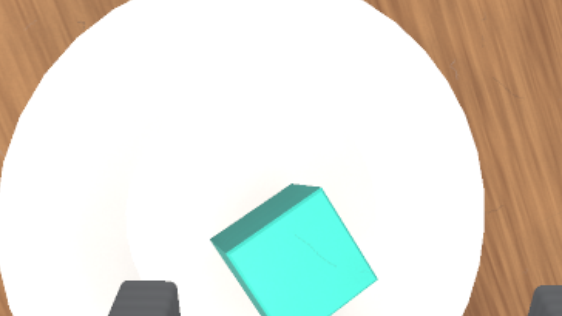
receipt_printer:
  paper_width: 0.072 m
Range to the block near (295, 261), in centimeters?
16.2 centimeters.
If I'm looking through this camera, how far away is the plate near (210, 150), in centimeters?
18.9 centimeters.
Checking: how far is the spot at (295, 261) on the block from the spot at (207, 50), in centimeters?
7 centimeters.
